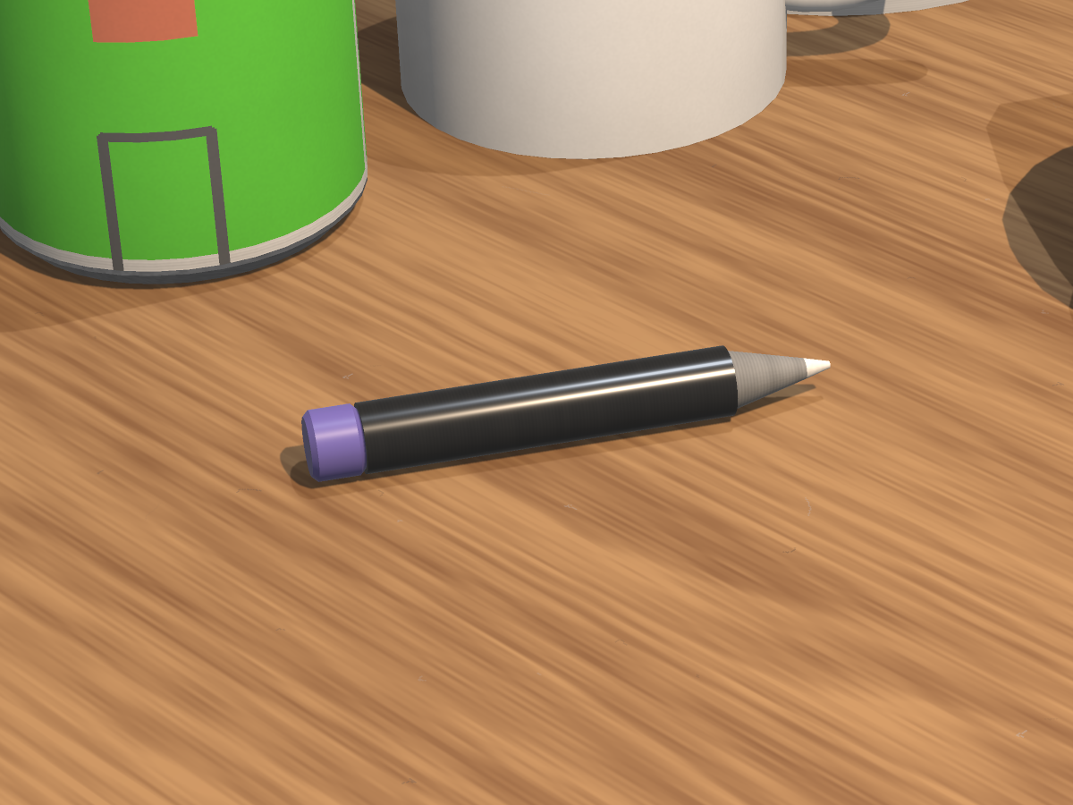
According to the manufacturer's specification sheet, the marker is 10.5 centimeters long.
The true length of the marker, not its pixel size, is 10.5 centimeters.
